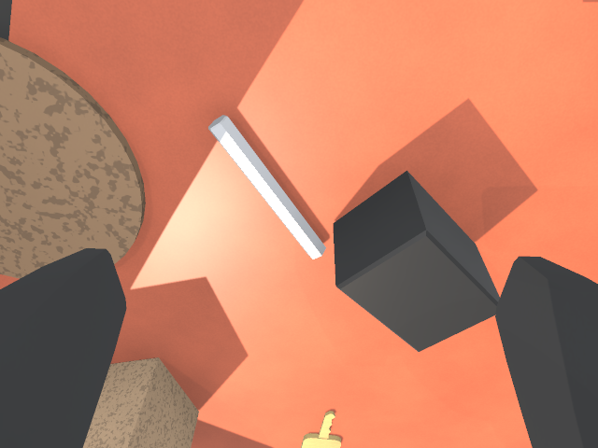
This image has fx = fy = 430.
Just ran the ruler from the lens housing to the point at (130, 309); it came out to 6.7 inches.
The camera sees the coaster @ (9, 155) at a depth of 4.9 inches.
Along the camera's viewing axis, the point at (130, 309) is 6.7 inches out.
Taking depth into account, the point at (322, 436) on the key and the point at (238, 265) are 4.8 inches apart.
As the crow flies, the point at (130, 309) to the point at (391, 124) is 4.8 inches.
